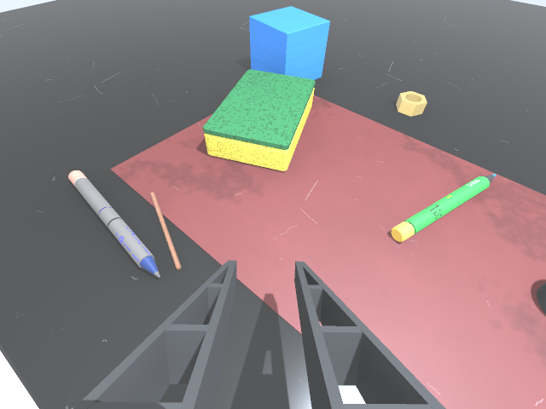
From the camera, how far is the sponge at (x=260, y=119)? About 24.6 cm from the camera.
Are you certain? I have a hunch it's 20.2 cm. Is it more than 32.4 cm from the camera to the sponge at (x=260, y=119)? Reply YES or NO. NO
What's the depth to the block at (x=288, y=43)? I'd say 29.5 cm.
